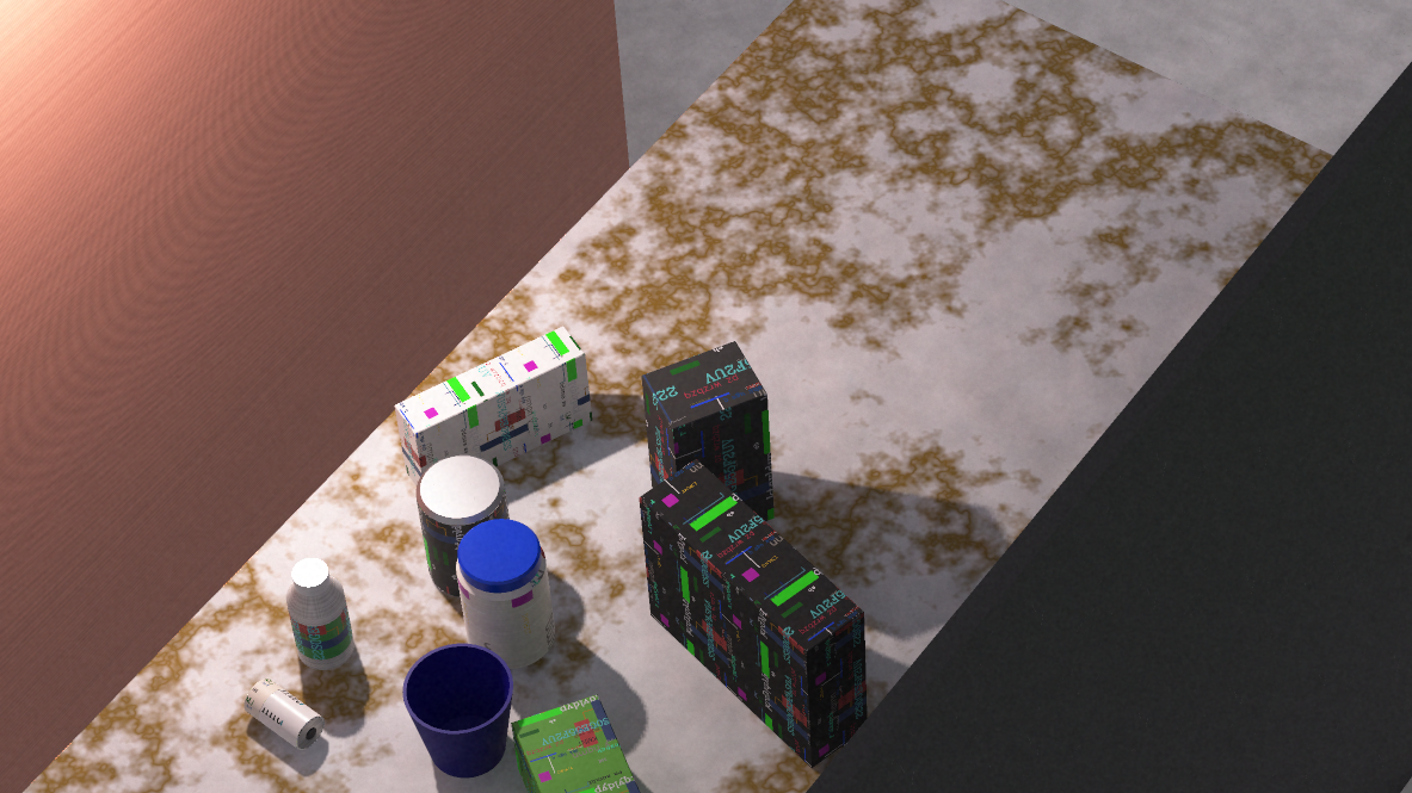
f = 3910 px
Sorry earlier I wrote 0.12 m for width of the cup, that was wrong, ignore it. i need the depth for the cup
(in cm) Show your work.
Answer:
Real size ≈ 8.4 cm
Endpoints: (408, 710), (510, 710)
Size in pixels = 510 − 408 = 102 px
Depth = focal length × real size / size in pixels = 3910 × 8.4 / 102 = 322.0 cm
